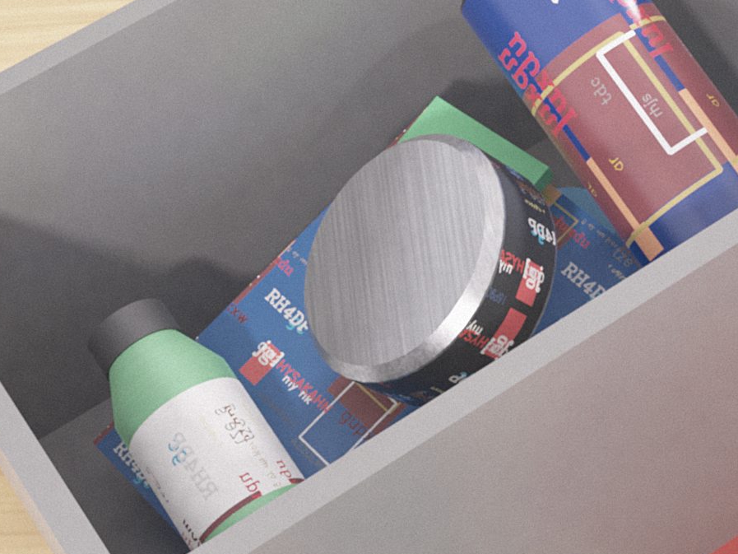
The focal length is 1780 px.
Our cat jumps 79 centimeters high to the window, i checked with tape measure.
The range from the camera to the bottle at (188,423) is 57 centimeters.
